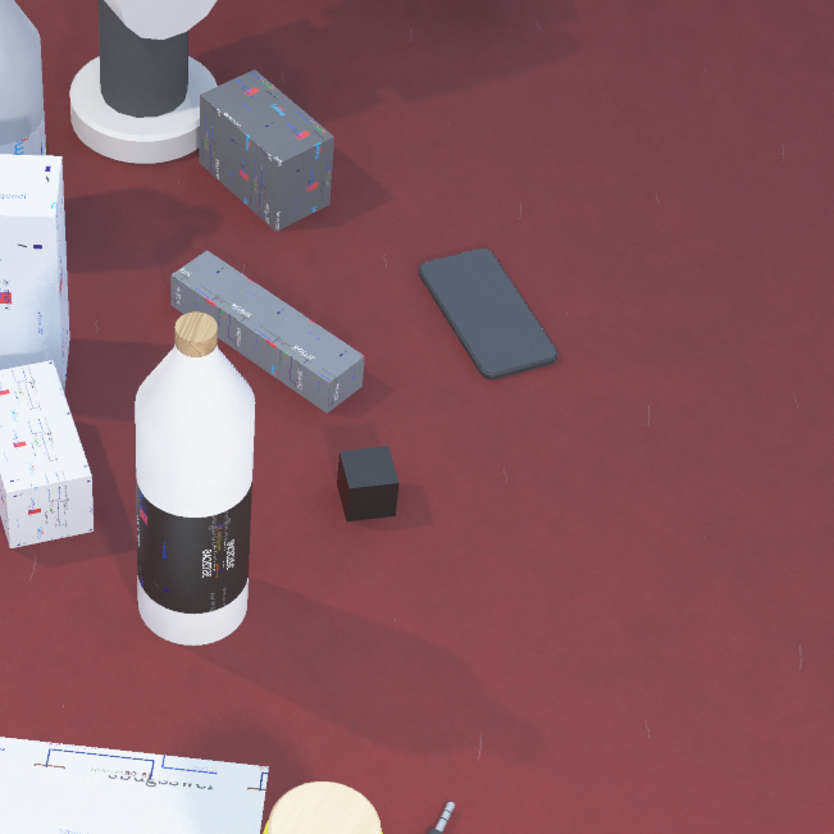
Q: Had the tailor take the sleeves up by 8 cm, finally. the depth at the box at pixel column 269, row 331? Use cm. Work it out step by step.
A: True size: about 5.8 cm
Opposite edges: (248, 358), (285, 303)
Apparent size = sqrt((285 - 248)^2 + (358 - 303)^2) = 66 px
Focal length: about 2410 px
Depth = focal length * true size / apparent size = 2410 * 5.8 / 66 = 211.8 cm
